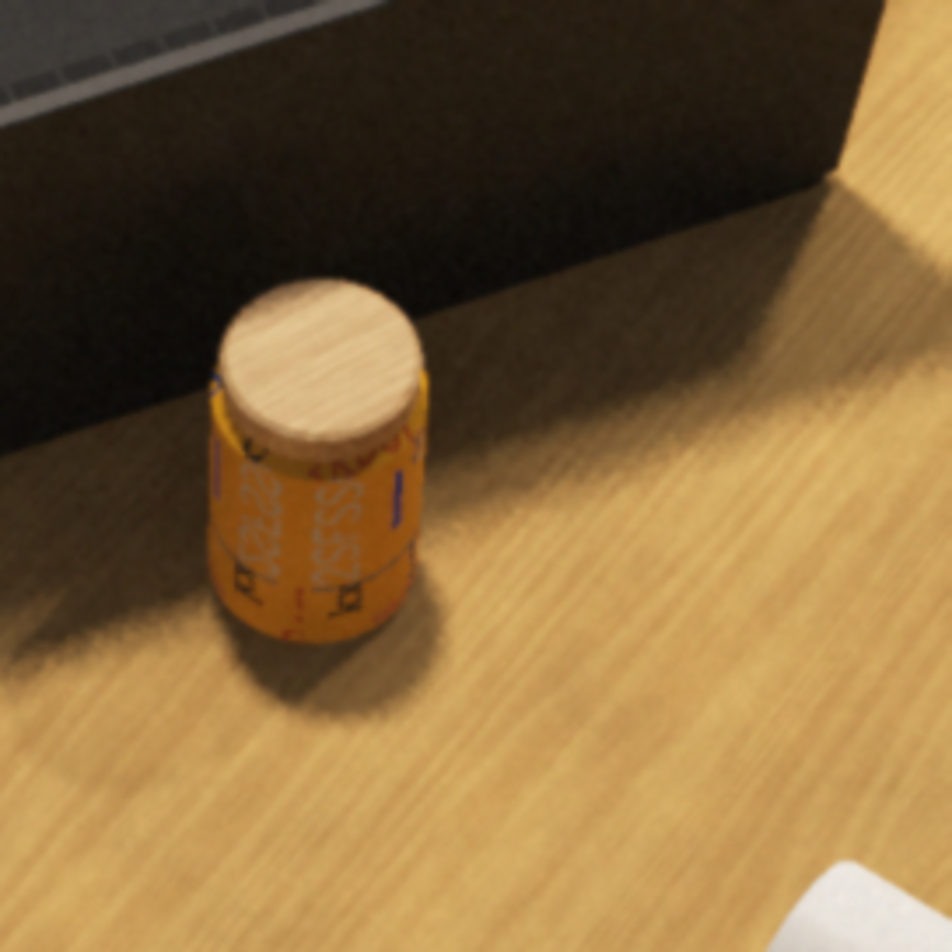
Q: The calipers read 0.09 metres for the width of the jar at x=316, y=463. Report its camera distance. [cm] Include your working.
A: True span ≈ 9.0 cm (given)
Endpoints: (211, 462), (421, 462)
Span in the image = 421 − 211 = 210 px
Focal length ≈ 7260 px
Distance = focal length × true span / span in the image = 7260 × 9.0 / 210 = 311.1 cm
